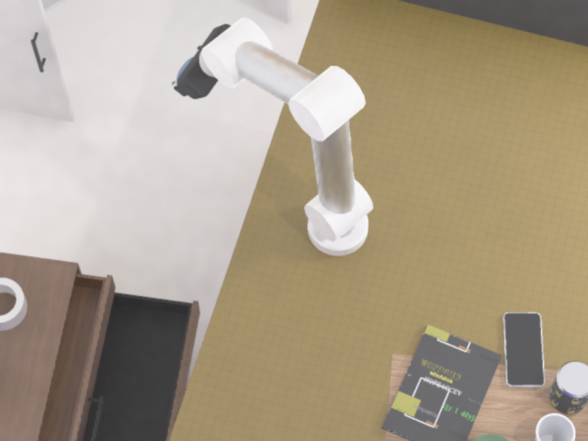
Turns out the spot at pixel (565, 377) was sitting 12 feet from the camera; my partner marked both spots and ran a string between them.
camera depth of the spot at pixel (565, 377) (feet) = 12
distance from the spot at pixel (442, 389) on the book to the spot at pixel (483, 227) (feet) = 1.5
